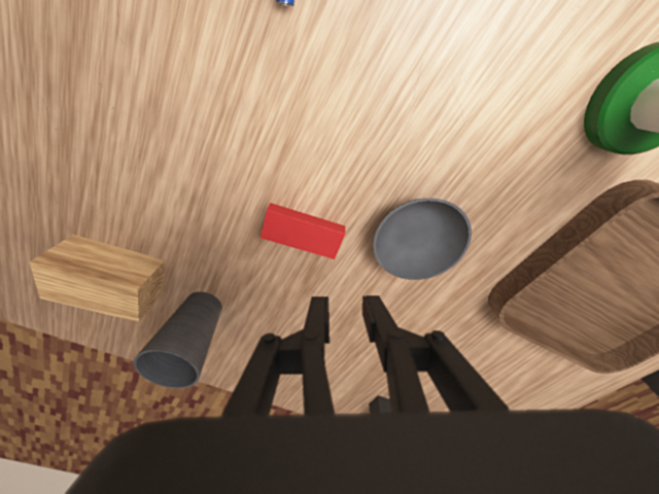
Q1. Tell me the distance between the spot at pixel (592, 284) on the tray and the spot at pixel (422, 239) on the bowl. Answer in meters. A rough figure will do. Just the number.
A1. 0.24

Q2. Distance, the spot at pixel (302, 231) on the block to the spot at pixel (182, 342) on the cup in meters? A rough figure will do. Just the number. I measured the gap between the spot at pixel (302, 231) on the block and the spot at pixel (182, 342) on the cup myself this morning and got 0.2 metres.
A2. 0.2

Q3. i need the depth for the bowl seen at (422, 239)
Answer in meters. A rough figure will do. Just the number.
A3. 0.36

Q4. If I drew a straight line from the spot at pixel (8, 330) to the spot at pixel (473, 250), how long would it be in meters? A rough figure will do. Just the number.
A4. 2.88

